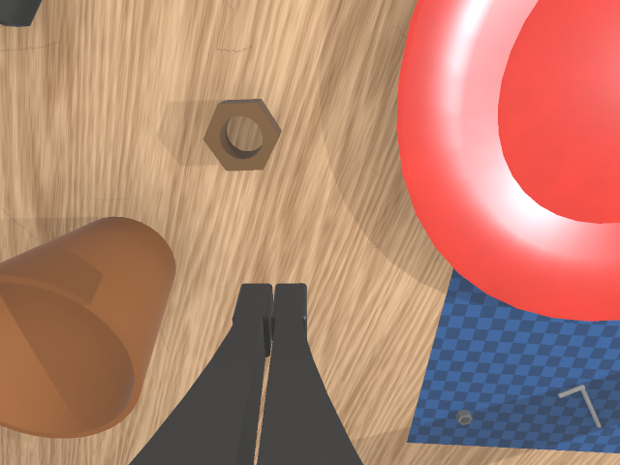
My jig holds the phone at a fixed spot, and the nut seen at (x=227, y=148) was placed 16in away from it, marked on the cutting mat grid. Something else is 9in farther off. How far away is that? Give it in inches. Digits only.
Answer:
25
